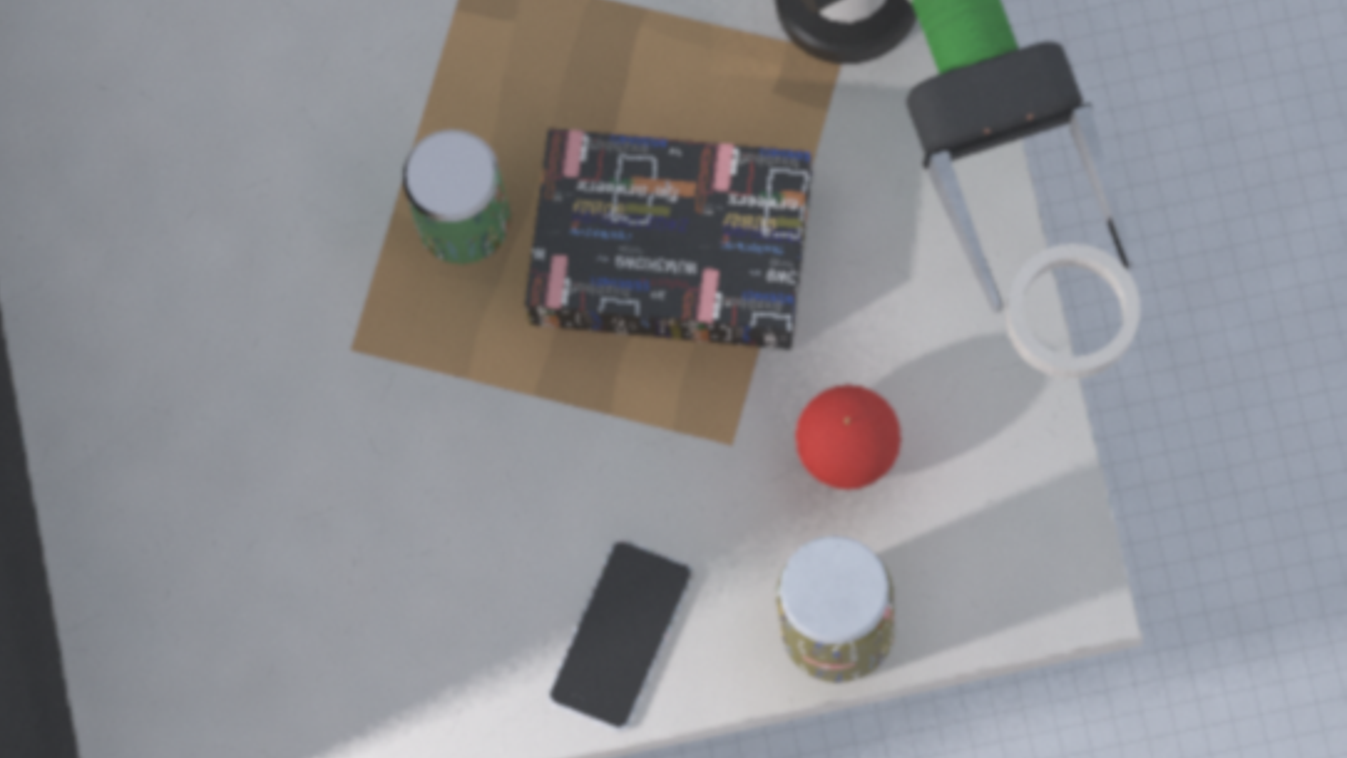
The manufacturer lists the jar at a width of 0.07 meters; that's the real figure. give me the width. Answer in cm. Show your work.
True size = 7.0 cm (as stated)
There's nothing to calculate: the width is 7.0 cm.
